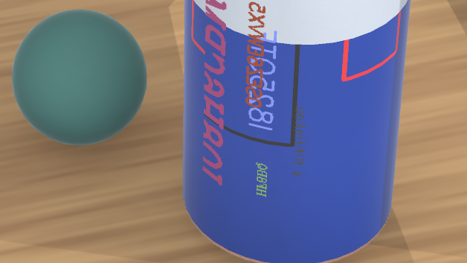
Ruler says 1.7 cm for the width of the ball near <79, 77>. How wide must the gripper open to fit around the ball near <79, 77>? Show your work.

Physical span = 1.7 cm (your figure)
No estimate is needed, so the answer is 1.7 cm.
